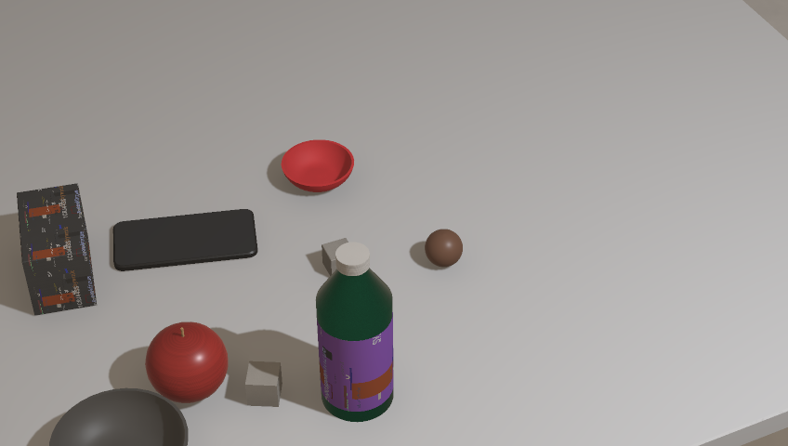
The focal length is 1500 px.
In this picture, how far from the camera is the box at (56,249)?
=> 1.48 meters.
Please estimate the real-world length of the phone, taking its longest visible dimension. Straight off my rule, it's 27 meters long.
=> That 27 meters doesn't fit this picture. I'd estimate 0.15 meters.
